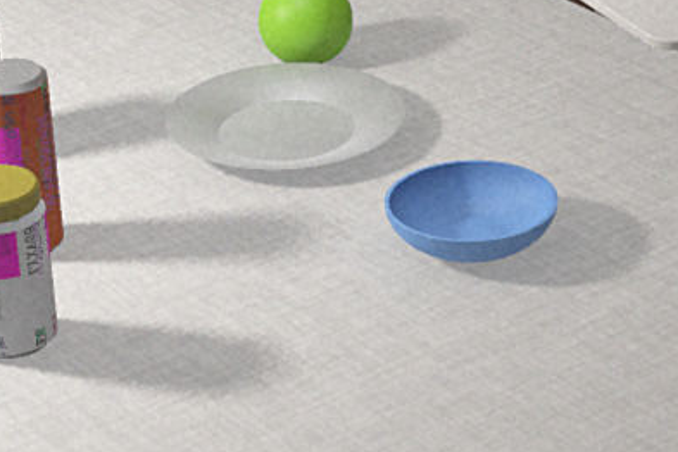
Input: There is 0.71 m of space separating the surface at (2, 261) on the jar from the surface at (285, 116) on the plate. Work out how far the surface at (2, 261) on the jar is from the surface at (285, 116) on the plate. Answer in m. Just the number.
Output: 0.71
